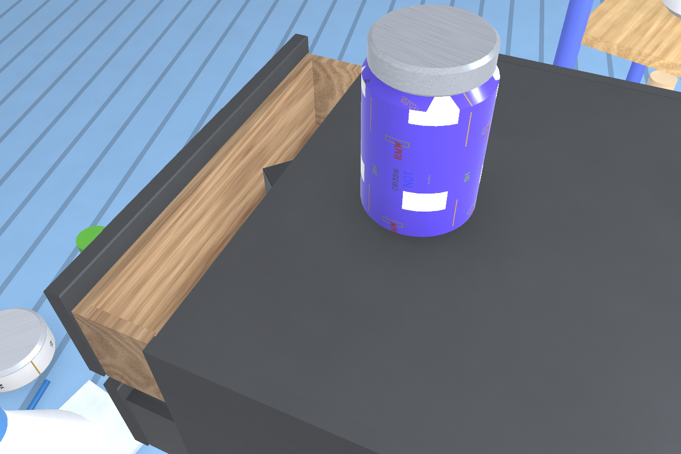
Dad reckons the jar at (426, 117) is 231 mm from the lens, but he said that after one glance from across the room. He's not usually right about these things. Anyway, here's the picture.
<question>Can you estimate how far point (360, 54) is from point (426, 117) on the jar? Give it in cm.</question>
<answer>approx. 80.6 cm</answer>
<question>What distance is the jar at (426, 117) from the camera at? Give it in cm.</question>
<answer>approx. 28.7 cm</answer>
